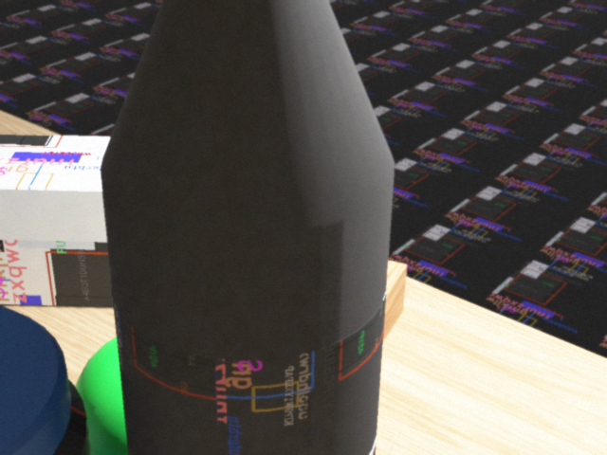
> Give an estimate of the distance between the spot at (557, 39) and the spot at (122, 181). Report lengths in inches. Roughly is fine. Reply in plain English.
Roughly 104 in in a straight line.
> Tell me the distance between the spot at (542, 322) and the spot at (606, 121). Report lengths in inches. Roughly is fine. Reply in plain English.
Straight line: 33 in.
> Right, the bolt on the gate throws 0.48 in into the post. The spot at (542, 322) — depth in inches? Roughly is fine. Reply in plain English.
It's 62 in away.
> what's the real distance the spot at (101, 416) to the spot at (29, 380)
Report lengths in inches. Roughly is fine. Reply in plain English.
Somewhere around 5 in.
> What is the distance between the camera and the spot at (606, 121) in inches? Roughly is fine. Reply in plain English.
Roughly 88 in from the viewpoint.
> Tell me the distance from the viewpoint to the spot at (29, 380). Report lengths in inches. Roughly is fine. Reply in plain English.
Maybe 10 in.
